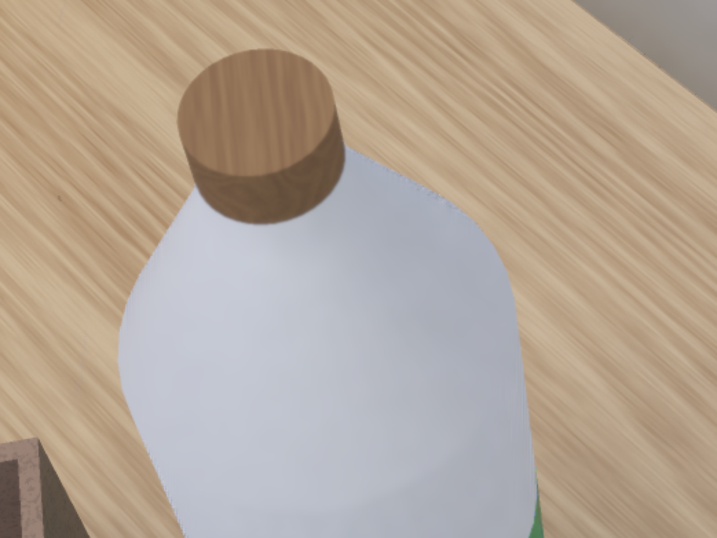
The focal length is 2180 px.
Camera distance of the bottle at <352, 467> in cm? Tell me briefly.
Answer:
In camera coordinates, the bottle at <352, 467> has a depth of 44.7 centimeters.
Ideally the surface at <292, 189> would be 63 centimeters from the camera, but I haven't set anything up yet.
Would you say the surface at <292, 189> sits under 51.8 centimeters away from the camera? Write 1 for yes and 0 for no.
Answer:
1
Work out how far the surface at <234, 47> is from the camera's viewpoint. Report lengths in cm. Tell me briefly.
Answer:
Along the camera's viewing axis, the surface at <234, 47> is 82.7 centimeters out.
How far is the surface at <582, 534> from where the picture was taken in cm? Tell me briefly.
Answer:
The surface at <582, 534> is at a depth of 69.7 centimeters.
